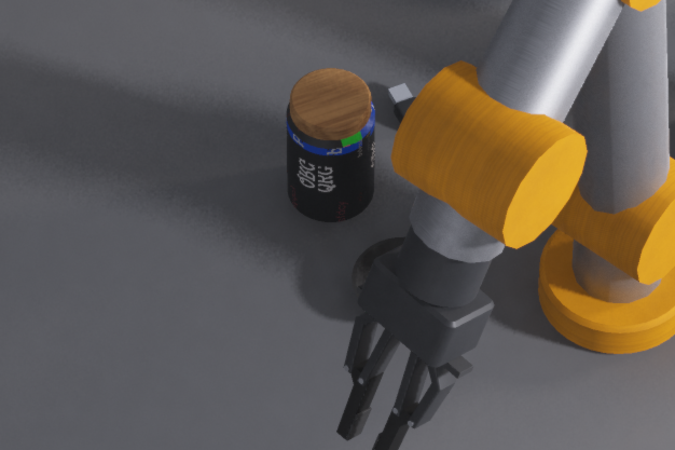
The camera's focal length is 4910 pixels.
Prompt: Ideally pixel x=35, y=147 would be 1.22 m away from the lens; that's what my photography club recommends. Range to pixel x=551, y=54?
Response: 3.39 m

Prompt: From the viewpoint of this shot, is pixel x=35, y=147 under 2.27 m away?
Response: no

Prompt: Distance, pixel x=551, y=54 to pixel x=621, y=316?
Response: 0.43 m

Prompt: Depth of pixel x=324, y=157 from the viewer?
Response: 3.81 m

